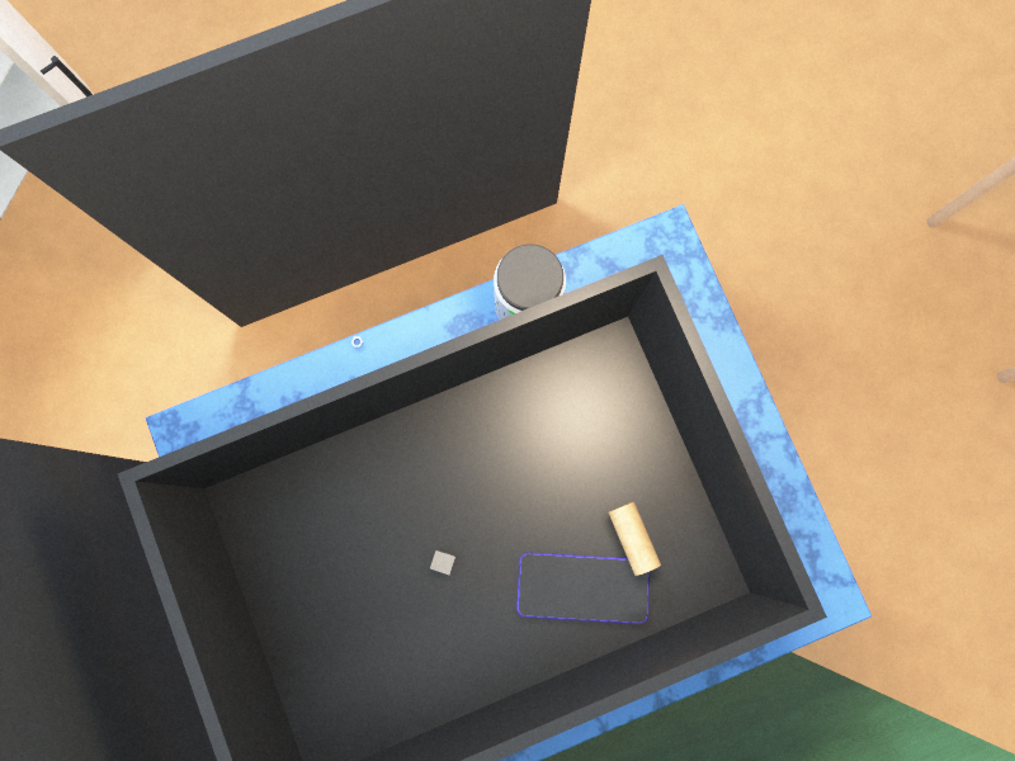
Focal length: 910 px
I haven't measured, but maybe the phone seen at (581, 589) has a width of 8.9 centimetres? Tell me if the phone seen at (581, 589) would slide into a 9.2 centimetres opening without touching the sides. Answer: Yep.
